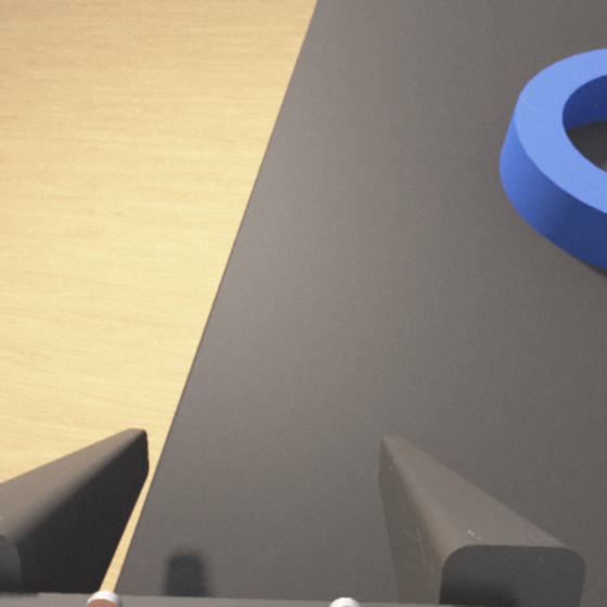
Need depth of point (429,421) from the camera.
about 150 mm

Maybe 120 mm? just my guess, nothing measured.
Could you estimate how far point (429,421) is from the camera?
about 150 mm

